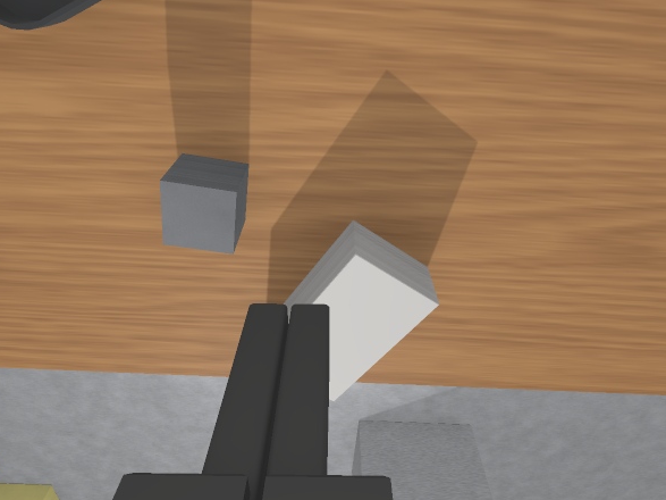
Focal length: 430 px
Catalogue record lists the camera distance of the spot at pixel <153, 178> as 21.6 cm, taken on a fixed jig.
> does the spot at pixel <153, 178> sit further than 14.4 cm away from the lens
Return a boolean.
True
